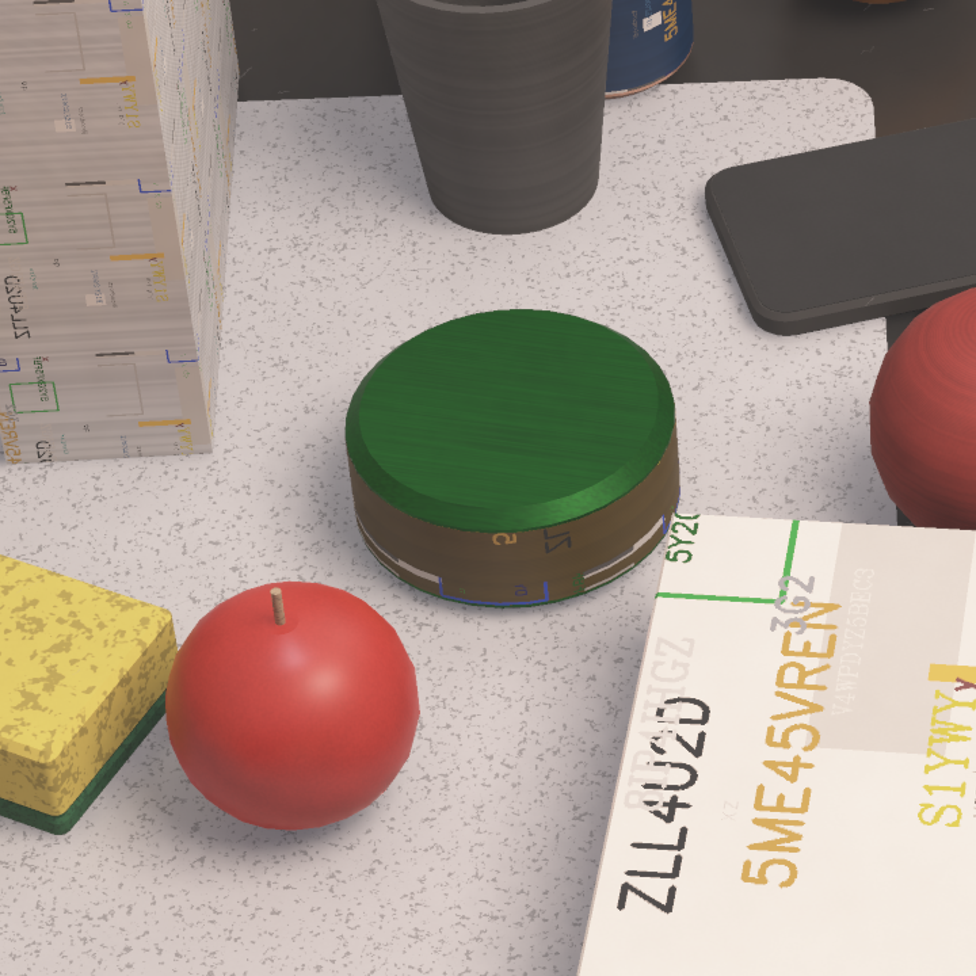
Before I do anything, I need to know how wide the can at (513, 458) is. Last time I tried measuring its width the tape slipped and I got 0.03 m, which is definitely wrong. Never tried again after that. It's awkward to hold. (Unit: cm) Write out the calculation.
Distance ≈ 121.6 cm
Edges: (351, 480), (677, 436)
Size in pixels = √((677 - 351)² + (480 - 436)²) = 329 px
Focal length ≈ 4770 px
Real size = distance × size in pixels / focal length = 121.6 × 329 / 4770 = 8.4 cm
